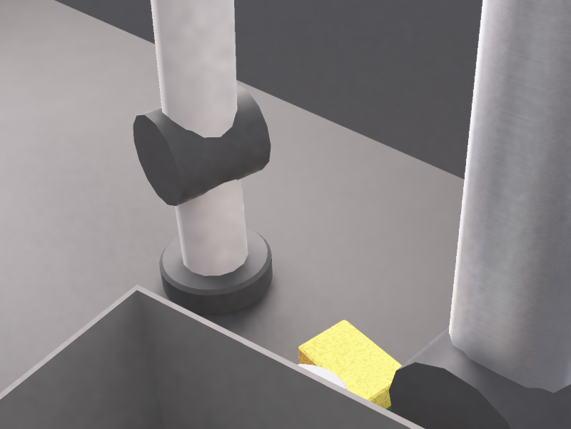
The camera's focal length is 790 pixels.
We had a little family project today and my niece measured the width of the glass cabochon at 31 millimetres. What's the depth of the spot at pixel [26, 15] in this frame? 1538 millimetres.
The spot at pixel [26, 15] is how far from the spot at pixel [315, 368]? 1189 millimetres.
